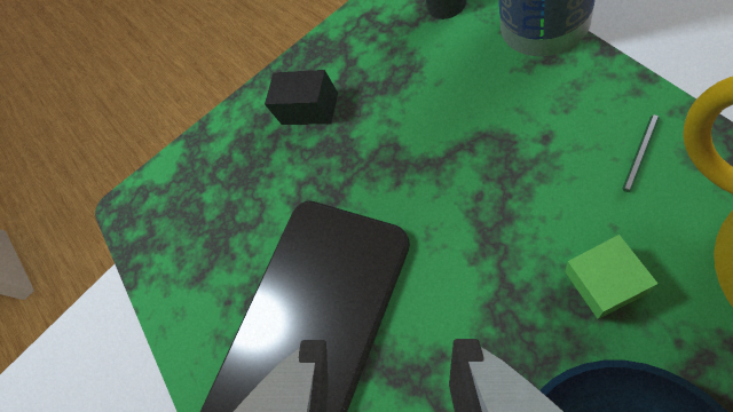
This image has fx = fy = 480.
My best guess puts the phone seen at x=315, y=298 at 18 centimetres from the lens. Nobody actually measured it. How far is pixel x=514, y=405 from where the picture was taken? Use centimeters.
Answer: 10.4
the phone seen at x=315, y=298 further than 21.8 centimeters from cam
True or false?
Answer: true
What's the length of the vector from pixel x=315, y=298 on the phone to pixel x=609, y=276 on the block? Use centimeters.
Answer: 14.8
